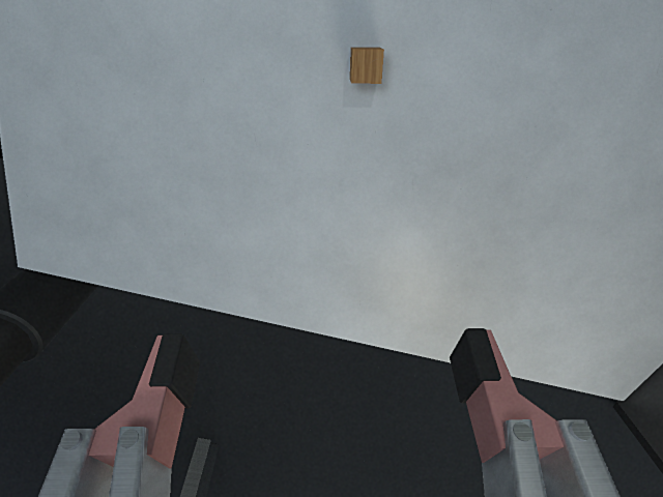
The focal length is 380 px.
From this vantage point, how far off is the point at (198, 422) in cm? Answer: The point at (198, 422) has a depth from the camera of 200.3 cm.
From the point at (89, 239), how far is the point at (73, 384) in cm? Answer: The Euclidean distance from the point at (89, 239) to the point at (73, 384) measures 186.4 cm.
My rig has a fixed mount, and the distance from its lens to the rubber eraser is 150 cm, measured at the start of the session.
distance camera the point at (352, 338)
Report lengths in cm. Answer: The point at (352, 338) sits 49.7 cm from the camera.
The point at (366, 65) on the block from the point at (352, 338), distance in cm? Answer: In the real scene, the point at (366, 65) on the block and the point at (352, 338) are separated by 32.2 cm, point to point.
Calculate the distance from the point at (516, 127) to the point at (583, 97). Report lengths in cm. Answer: The point at (516, 127) and the point at (583, 97) are 6 cm apart.
